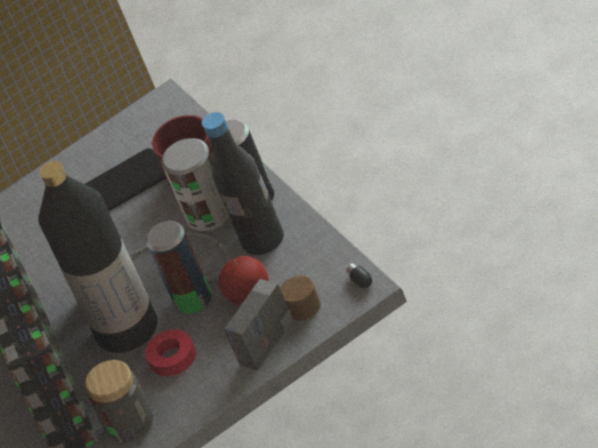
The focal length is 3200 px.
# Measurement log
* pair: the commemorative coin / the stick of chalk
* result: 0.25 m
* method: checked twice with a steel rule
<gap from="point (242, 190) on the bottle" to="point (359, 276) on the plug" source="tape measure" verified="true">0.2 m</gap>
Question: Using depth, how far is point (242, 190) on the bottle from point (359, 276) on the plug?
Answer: 0.2 m.

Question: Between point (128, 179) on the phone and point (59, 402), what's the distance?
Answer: 0.5 m.

